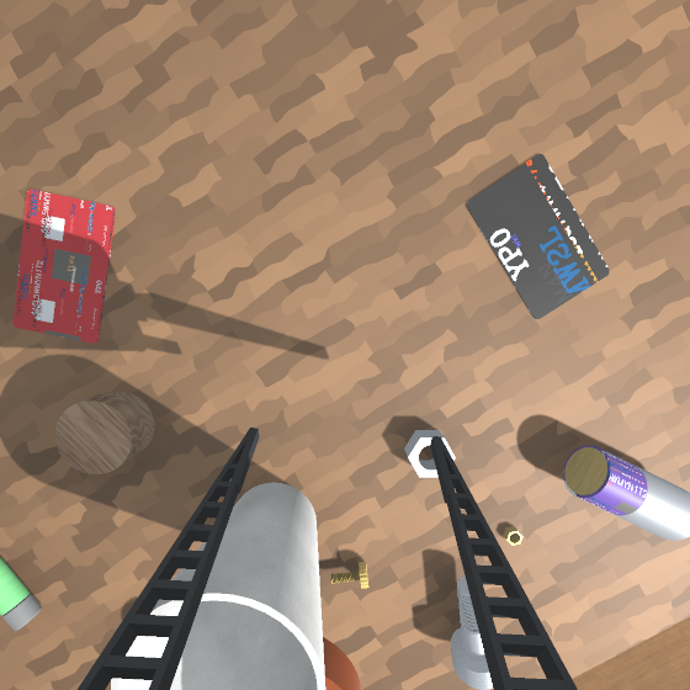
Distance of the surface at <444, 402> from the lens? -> ~21.7 cm.
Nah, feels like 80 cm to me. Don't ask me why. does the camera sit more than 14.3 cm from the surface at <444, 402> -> Yes.
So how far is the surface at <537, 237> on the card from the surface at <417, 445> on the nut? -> ~14.8 cm.
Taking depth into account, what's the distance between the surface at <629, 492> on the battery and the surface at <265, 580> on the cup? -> ~20 cm.
